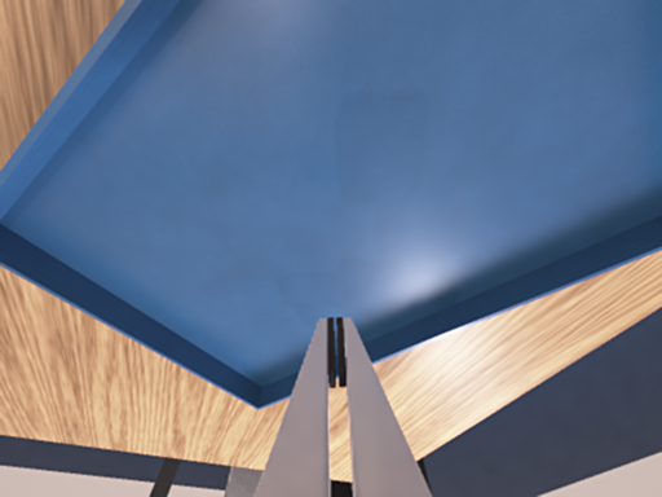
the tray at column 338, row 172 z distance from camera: 125 mm
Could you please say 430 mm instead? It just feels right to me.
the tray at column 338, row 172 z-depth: 125 mm
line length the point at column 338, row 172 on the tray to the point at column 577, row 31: 102 mm
